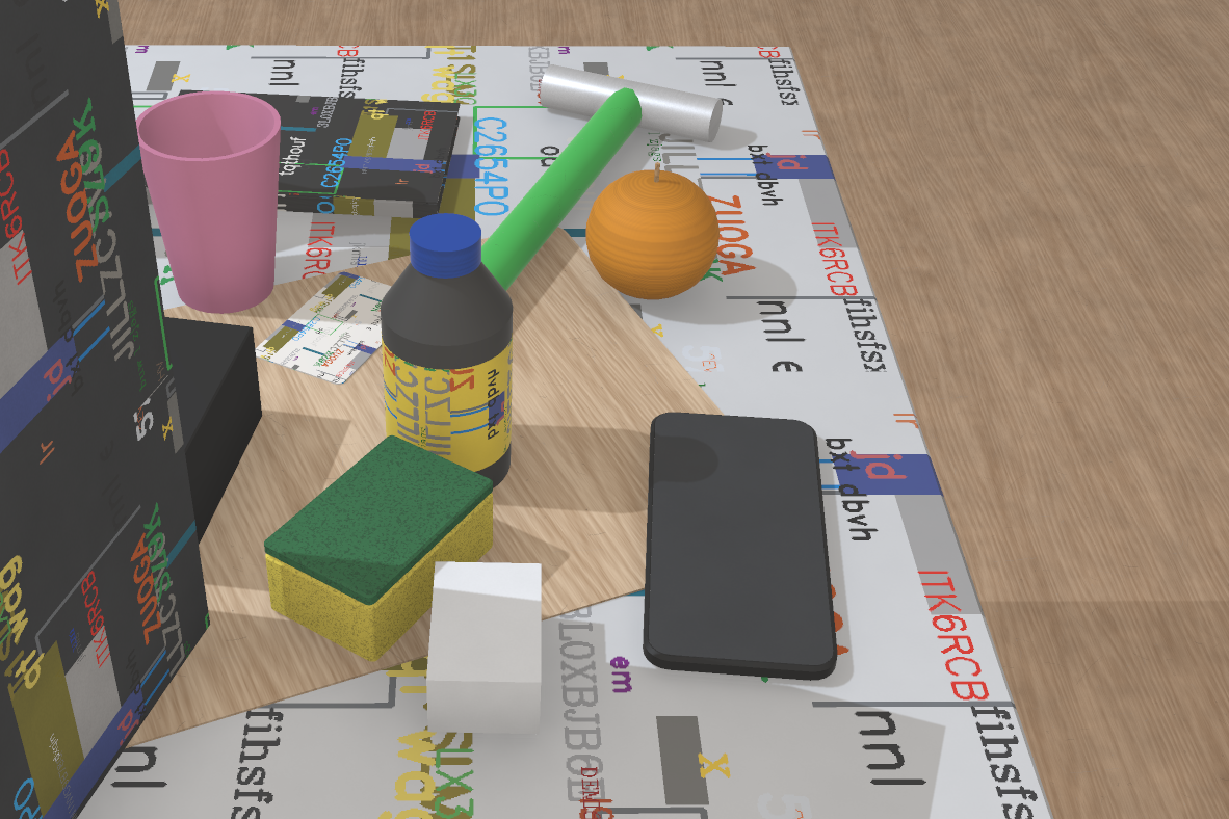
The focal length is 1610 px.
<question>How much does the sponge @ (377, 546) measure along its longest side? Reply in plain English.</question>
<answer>Along its longest axis, the sponge @ (377, 546) measures 93 millimeters.</answer>
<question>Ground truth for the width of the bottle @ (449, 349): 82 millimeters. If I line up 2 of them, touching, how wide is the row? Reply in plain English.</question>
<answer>That would be 164 millimeters.</answer>
